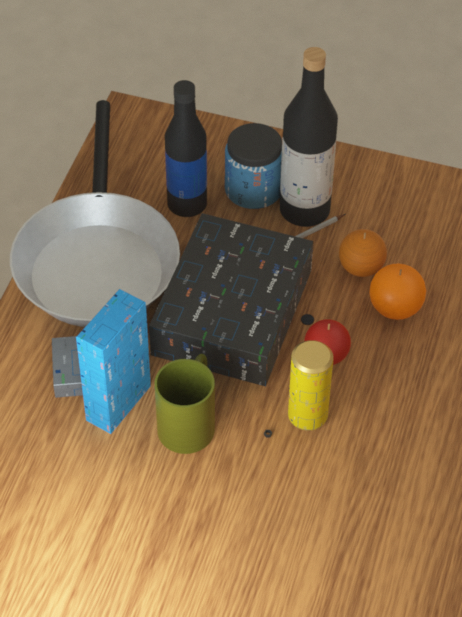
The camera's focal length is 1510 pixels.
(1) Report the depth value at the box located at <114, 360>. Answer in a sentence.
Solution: The depth at the box located at <114, 360> is 190 cm.
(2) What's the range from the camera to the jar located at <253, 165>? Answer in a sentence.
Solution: The depth at the jar located at <253, 165> is 218 cm.
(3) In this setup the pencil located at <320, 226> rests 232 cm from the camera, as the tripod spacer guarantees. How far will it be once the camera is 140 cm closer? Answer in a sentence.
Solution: Going by the figure you gave, it's 92 cm.
